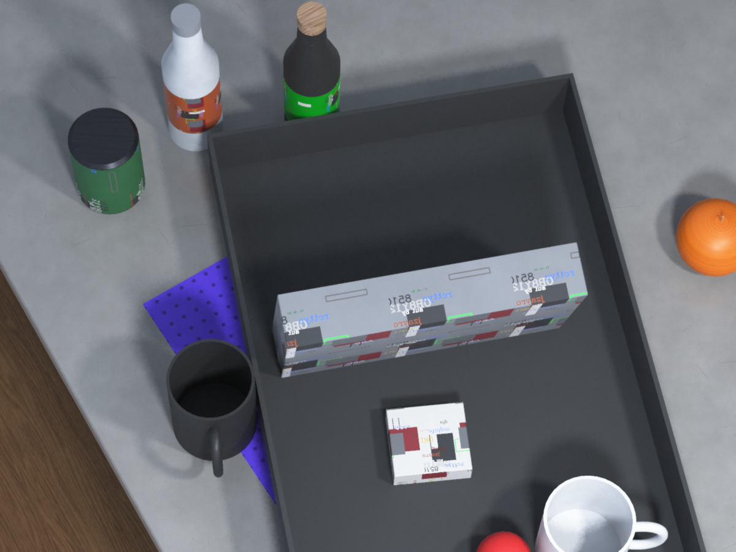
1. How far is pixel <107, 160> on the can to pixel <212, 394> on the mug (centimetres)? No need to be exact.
~27 cm
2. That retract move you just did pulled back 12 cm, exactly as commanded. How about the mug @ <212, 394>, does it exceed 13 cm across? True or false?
false
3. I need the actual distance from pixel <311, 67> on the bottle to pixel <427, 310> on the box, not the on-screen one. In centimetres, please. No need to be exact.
~31 cm
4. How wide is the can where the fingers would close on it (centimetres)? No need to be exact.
~7 cm
